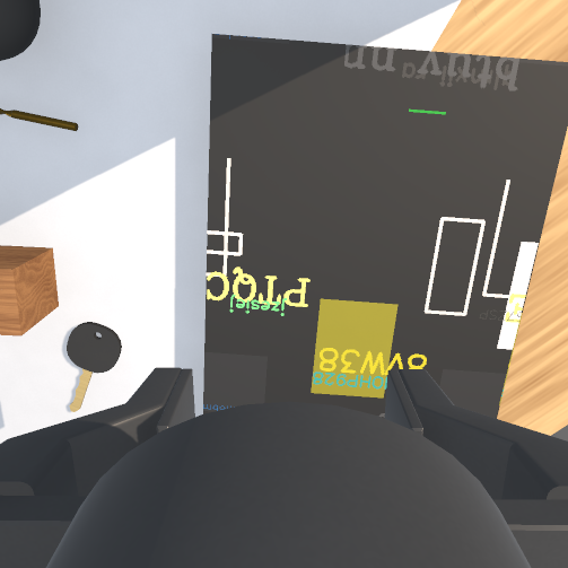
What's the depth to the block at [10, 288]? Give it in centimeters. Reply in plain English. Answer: Its depth is about 21.6 centimeters.
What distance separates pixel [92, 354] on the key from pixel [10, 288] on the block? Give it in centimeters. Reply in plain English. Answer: Around 6.1 centimeters.
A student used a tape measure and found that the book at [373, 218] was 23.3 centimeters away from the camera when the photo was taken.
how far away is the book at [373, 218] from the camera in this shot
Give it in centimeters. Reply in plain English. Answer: You said it's 23.3 centimeters.
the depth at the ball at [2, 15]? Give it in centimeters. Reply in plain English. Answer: That's 19.1 centimeters.
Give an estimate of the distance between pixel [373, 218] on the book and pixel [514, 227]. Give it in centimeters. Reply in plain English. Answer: 6.6 centimeters
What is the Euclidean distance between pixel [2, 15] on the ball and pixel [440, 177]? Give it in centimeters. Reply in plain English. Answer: Straight line: 18.8 centimeters.
